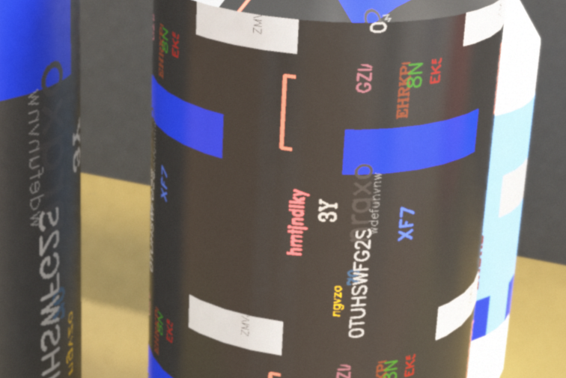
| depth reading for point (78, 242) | 31 cm |
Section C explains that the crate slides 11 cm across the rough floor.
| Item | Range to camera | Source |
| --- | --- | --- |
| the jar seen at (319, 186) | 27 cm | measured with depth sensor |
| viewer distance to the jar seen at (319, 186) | 27 cm |
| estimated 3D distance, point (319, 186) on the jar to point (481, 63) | 4 cm |
